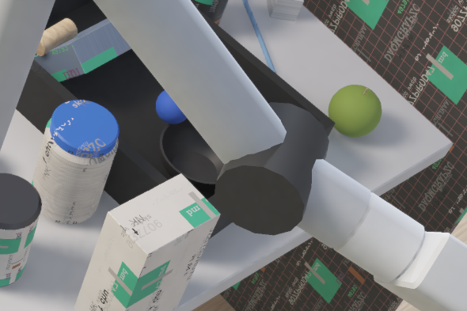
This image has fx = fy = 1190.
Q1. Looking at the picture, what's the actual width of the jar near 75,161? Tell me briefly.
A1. Looks like 0.08 metres.

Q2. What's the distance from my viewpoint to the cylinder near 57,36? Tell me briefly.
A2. It's roughly 1.44 metres from the lens.

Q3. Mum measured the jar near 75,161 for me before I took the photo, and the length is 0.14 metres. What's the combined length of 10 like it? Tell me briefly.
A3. It works out to 1.4 metres.

